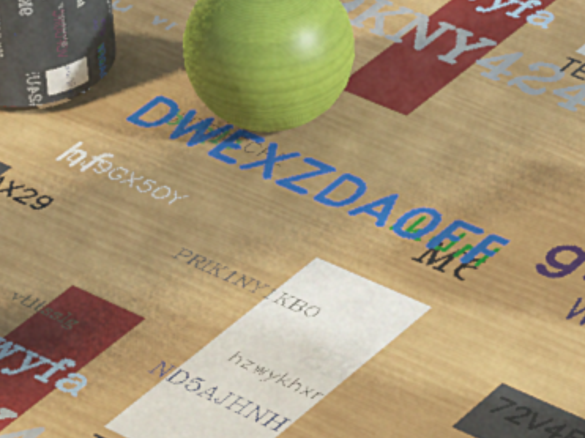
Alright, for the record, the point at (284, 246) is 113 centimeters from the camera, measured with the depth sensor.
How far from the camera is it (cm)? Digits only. 113
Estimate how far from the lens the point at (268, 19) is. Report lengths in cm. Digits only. 115
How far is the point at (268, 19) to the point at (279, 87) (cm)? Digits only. 2
